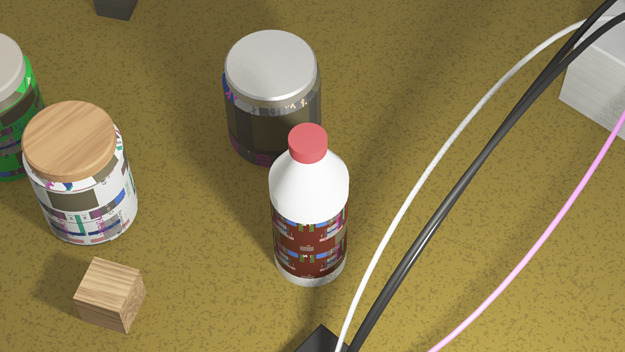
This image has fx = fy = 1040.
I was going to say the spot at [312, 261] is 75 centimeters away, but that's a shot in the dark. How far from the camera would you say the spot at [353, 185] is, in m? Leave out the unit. 0.985
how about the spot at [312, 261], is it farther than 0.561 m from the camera Yes.
